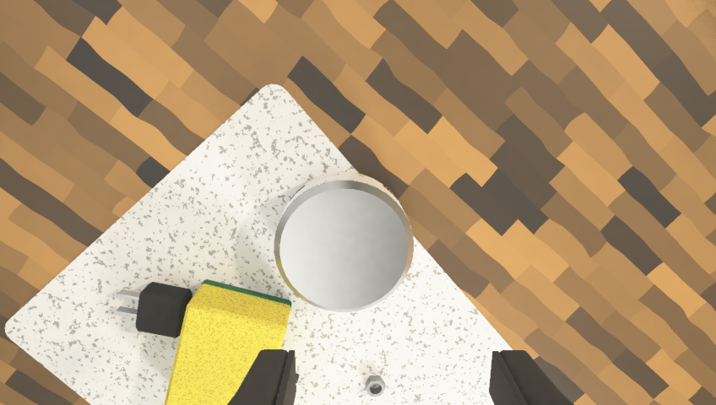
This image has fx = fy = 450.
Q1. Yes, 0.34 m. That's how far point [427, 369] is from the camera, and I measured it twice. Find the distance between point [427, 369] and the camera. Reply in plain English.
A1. Depth: 0.34 m.

